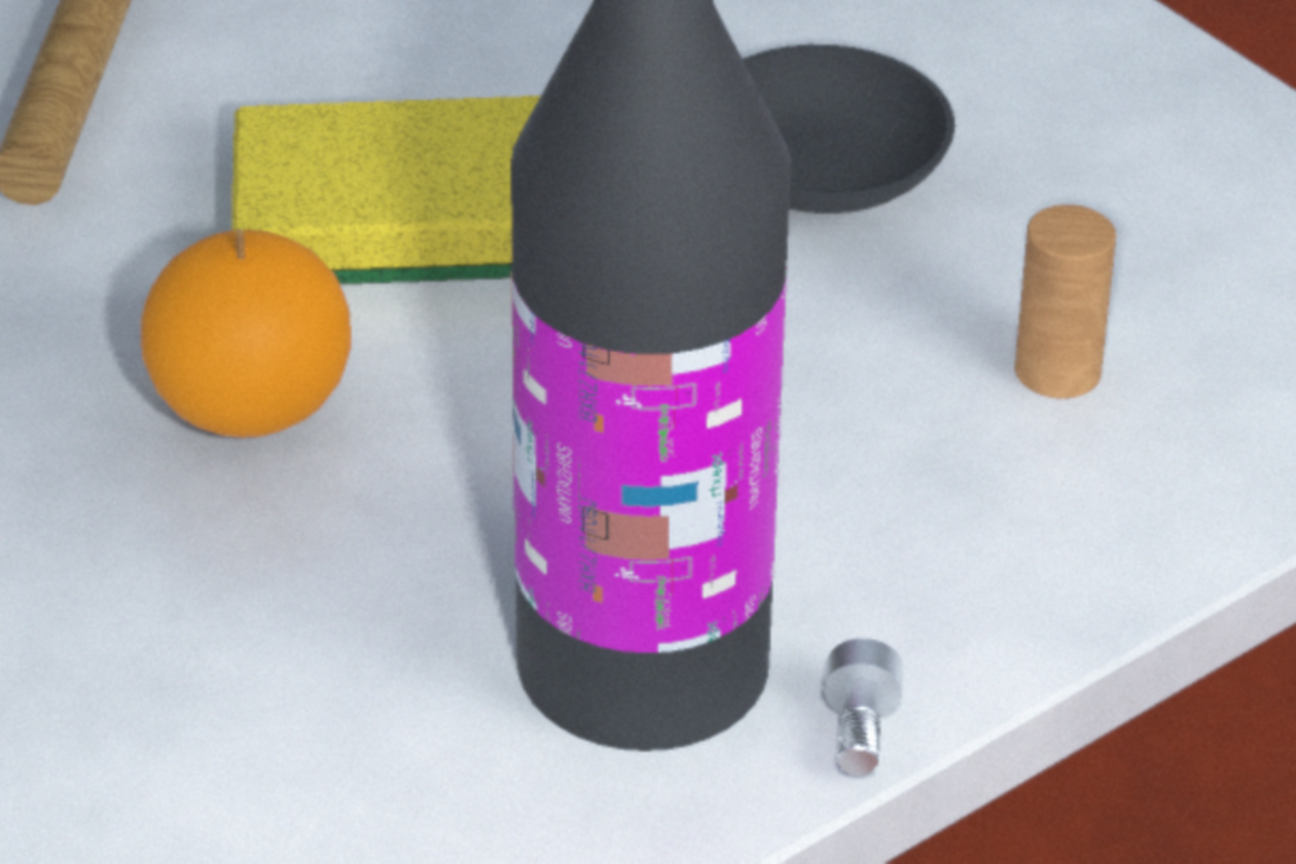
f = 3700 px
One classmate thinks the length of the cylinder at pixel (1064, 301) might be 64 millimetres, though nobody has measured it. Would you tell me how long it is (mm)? 65 millimetres
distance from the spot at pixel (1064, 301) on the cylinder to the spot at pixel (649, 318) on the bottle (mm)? 241 millimetres
